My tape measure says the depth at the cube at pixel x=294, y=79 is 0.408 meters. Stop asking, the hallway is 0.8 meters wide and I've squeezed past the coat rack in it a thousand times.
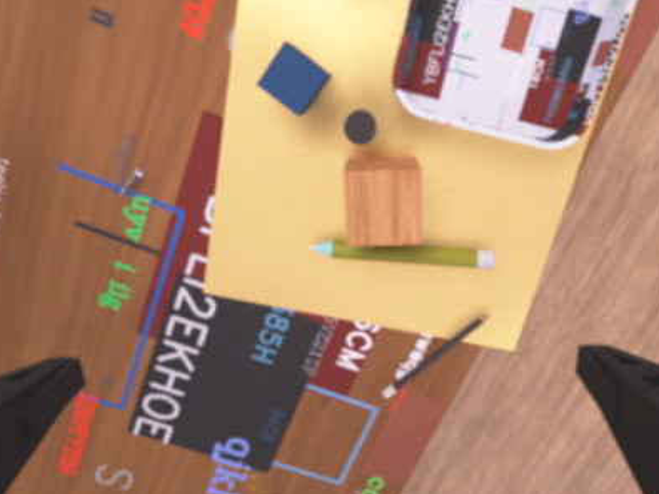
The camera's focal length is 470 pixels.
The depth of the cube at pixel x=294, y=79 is 0.408 meters.
